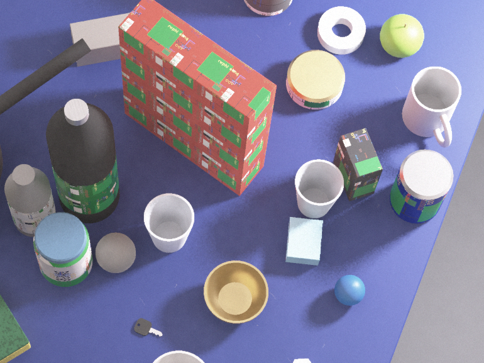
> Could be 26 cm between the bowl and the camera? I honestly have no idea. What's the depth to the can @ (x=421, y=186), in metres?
2.01 m.
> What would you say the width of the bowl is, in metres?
0.09 m.
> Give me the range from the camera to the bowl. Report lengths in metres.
2.06 m.
